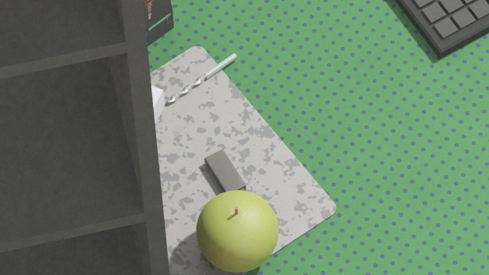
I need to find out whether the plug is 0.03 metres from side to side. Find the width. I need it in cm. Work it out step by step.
Depth ≈ 225.8 cm
Opposite edges: (215, 180), (234, 168)
Size in pixels = √((234 - 215)² + (180 - 168)²) = 22 px
Focal length ≈ 2600 px
Physical size = depth × size in pixels / focal length = 225.8 × 22 / 2600 = 1.9 cm
